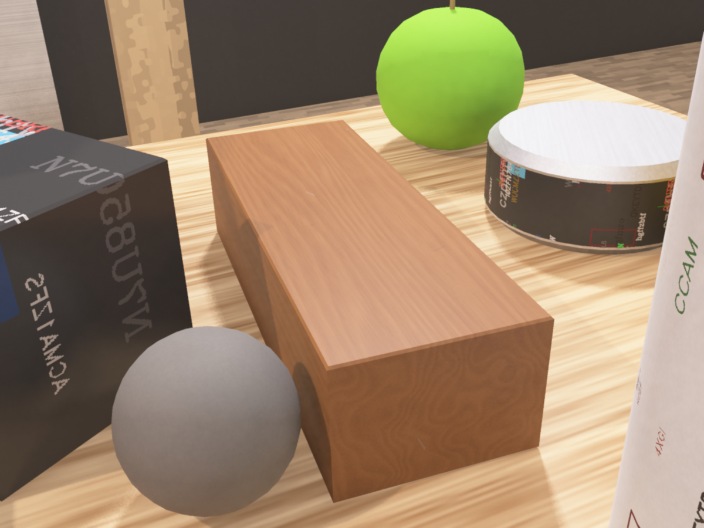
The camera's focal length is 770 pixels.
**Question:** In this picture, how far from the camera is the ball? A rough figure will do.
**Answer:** around 16 cm

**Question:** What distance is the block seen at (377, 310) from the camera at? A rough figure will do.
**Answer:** around 18 cm

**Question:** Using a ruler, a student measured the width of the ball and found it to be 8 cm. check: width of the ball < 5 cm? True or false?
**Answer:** false

